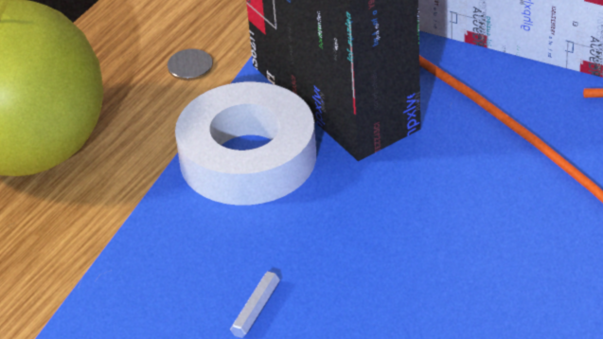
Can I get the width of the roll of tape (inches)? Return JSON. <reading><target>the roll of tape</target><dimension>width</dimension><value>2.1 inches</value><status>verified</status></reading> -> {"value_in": 2.1}
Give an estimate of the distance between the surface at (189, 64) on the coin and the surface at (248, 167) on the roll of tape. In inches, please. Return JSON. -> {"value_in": 3.5}
